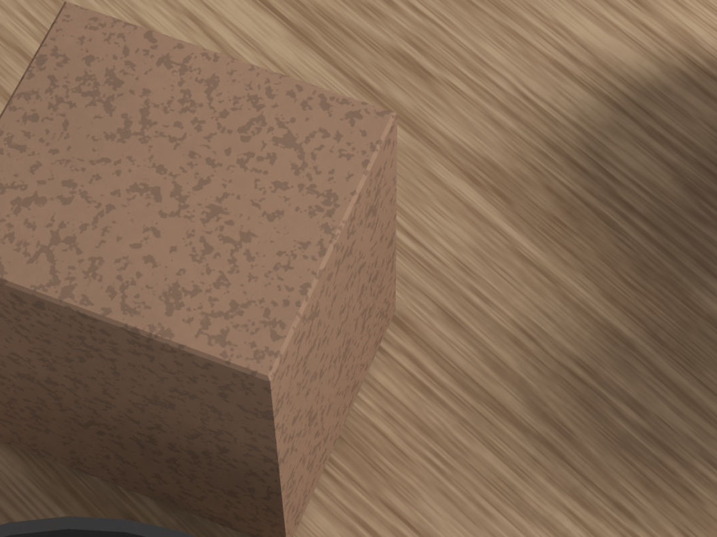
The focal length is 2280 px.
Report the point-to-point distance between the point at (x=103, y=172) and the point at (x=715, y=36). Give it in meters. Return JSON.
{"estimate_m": 0.21}
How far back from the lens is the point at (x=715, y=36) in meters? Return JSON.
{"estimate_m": 0.63}
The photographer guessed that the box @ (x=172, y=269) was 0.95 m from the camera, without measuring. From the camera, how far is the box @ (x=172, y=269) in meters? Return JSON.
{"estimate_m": 0.49}
